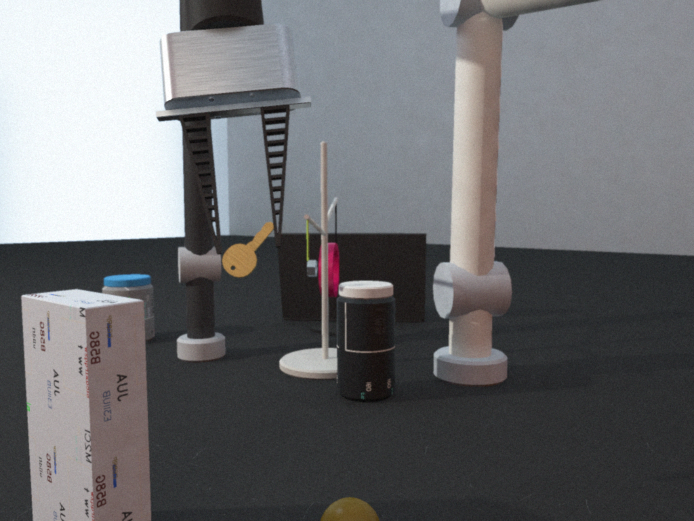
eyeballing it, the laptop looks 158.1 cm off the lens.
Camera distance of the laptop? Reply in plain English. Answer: Estimated at 120.6 cm.
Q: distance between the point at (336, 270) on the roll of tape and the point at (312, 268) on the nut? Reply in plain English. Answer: Straight line: 35.2 cm.
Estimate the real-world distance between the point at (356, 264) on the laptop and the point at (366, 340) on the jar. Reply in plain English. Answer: My estimate is 50.4 cm.
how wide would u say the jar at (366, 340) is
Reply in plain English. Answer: Probably around 7.3 cm.
